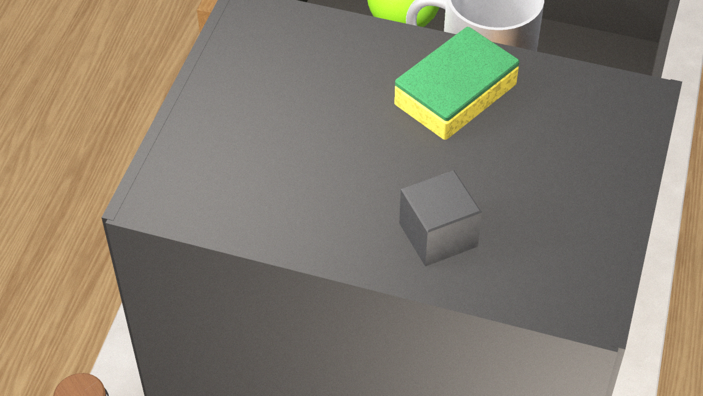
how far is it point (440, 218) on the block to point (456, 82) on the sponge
14.7 centimetres
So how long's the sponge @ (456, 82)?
9.2 centimetres
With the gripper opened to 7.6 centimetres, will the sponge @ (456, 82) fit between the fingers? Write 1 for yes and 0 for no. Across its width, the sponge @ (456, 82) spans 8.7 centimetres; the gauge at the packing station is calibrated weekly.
0
